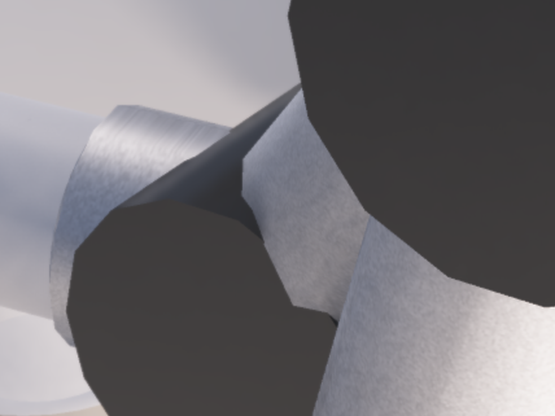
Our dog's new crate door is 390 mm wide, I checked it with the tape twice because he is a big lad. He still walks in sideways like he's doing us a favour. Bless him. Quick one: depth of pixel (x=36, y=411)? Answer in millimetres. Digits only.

860

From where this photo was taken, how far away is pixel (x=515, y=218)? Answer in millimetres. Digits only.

394

